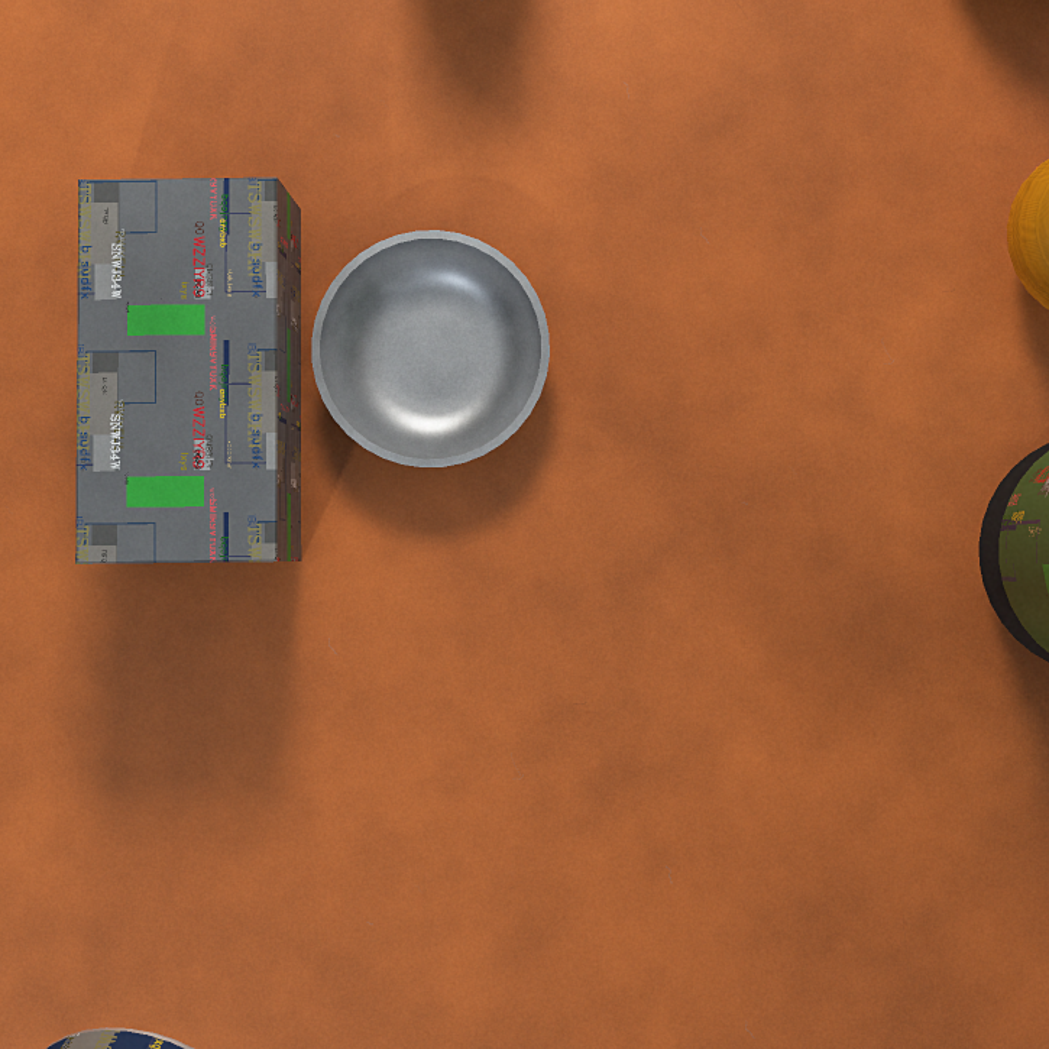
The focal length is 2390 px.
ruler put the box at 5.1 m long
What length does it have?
About 5.1 inches, going by the photo. Is 5.1 m a typo?
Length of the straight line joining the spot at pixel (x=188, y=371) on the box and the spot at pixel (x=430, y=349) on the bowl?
roughly 4.2 inches
